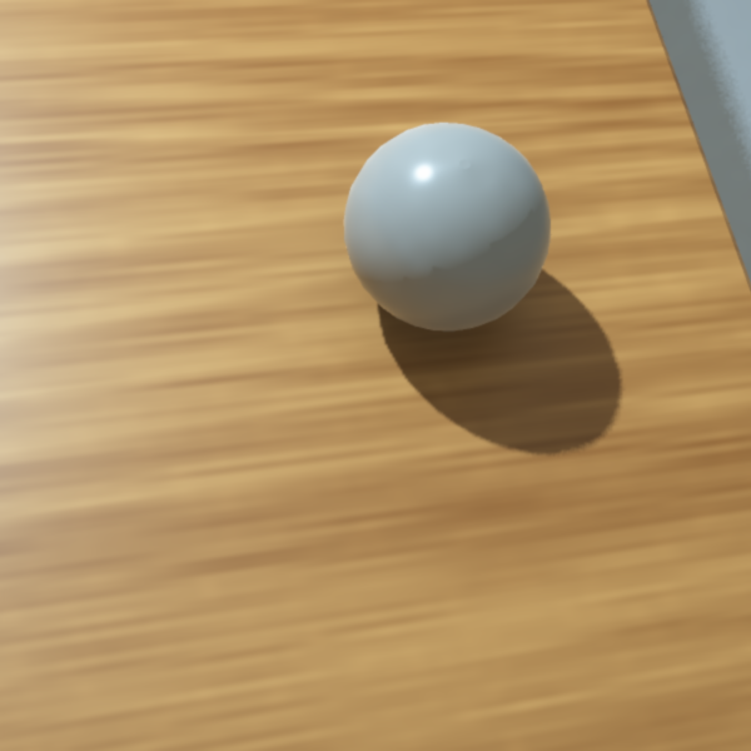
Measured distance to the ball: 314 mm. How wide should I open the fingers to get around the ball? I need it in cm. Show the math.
Distance: about 31.4 cm (from the question)
Edge pixels: (374, 153), (520, 299)
Apparent size = sqrt((520 - 374)^2 + (299 - 153)^2) = 206 px
Focal length: about 1460 px
Real size = distance * apparent size / focal length = 31.4 * 206 / 1460 = 4.4 cm
